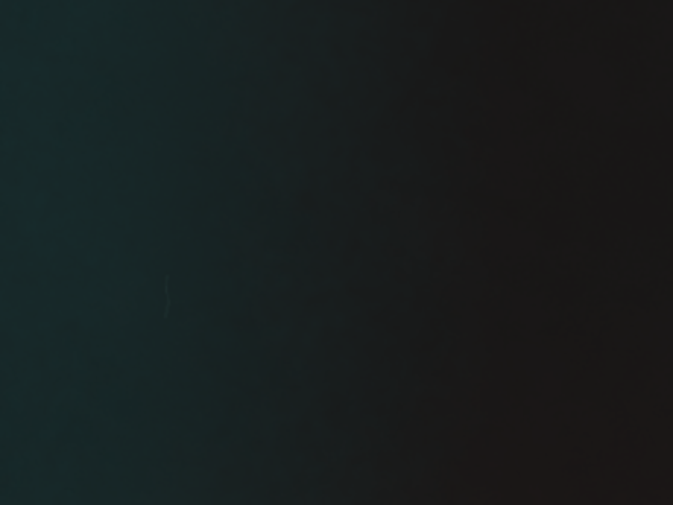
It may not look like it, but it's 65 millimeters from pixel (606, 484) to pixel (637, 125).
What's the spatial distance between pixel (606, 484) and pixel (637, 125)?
65 millimeters
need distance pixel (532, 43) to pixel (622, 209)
approx. 32 millimeters
